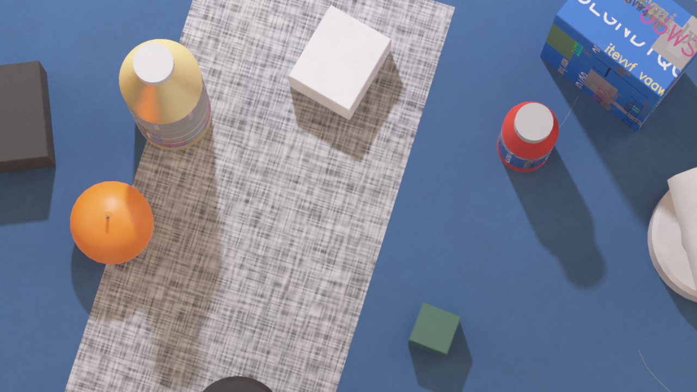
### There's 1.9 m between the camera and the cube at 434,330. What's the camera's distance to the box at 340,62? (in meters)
1.92

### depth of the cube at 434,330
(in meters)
1.9

